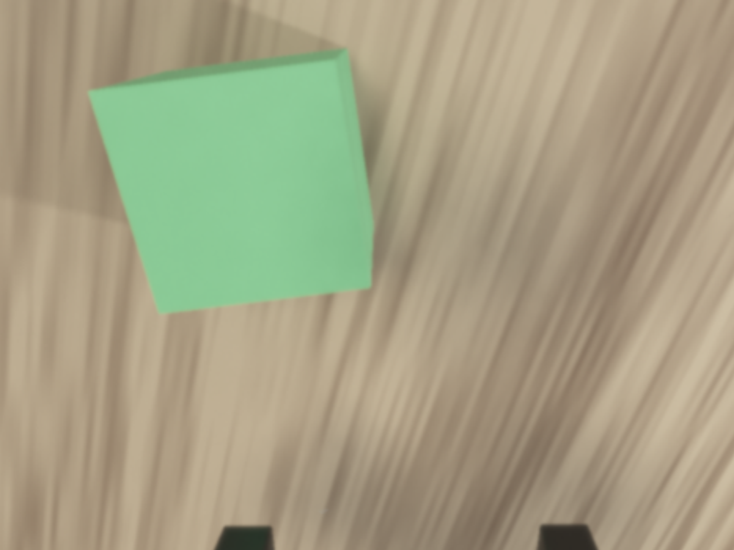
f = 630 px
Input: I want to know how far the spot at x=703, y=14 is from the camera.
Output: ~123 millimetres
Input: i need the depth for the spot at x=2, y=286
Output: ~148 millimetres
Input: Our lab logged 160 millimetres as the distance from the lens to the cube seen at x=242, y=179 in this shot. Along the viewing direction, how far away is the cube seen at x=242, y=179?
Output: 160 millimetres
